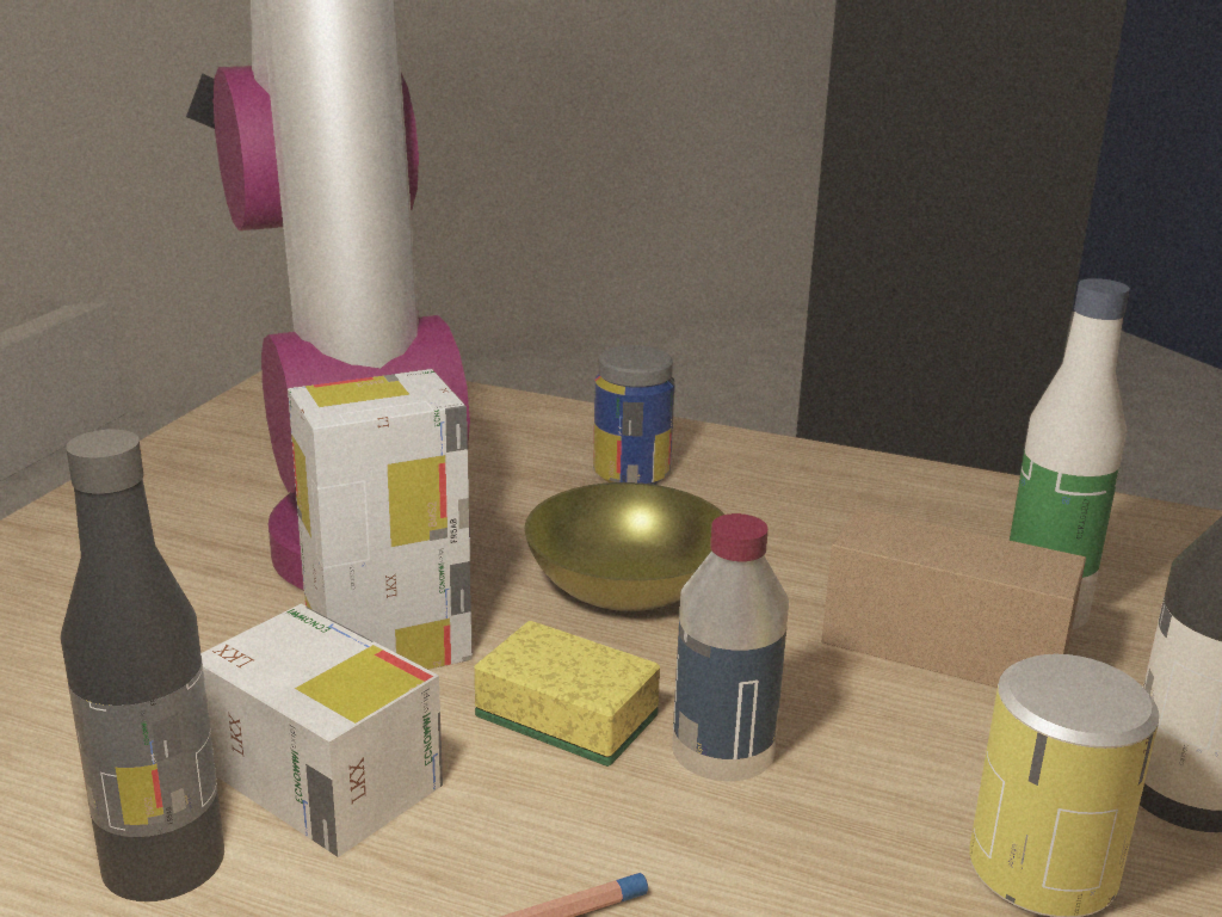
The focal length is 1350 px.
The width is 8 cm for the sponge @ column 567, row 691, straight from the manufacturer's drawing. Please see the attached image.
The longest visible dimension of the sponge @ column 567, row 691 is 13 cm.
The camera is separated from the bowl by 118 cm.
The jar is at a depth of 127 cm.
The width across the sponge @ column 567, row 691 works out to 8 cm.
